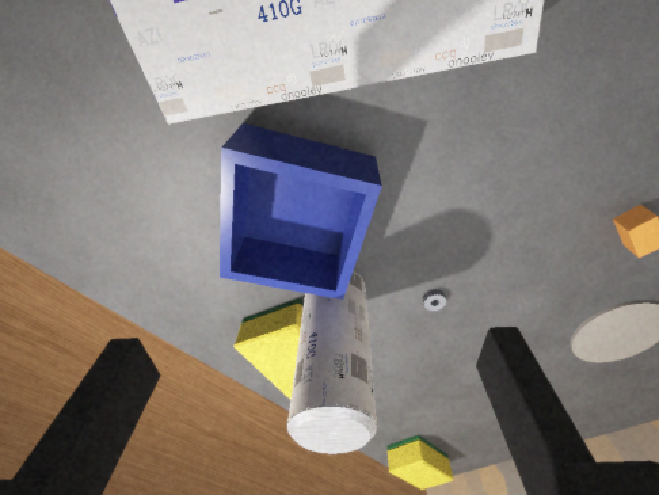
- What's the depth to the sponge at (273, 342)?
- approx. 0.289 m
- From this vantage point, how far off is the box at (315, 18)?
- approx. 0.153 m
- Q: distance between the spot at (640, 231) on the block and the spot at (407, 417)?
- approx. 0.33 m
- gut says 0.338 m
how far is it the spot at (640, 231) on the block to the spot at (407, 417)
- approx. 0.33 m
